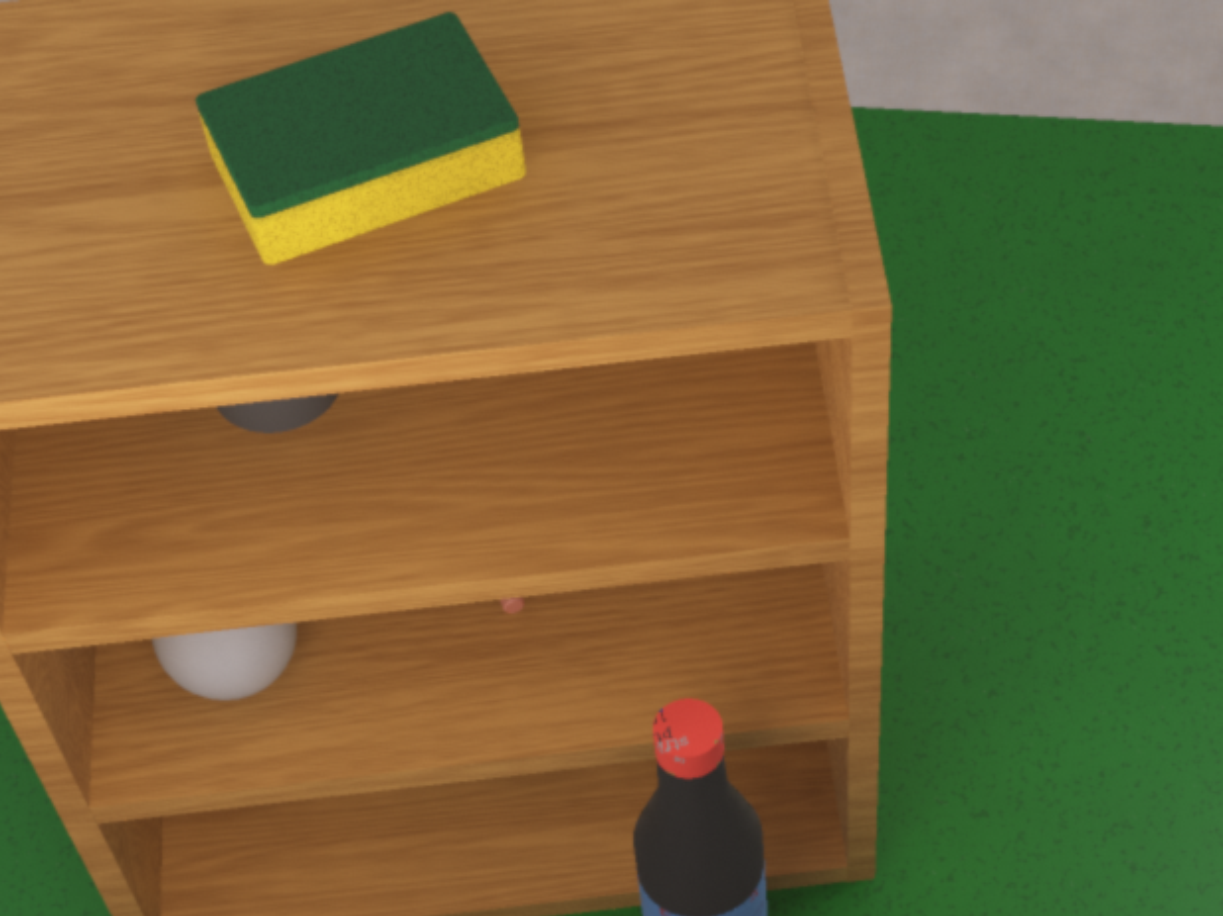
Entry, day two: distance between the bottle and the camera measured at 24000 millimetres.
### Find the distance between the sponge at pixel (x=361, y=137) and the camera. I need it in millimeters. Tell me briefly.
Maybe 901 millimetres.

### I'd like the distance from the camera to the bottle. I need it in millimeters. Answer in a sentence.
About 1081 millimetres, going by the photo. Is 24000 millimetres a typo?

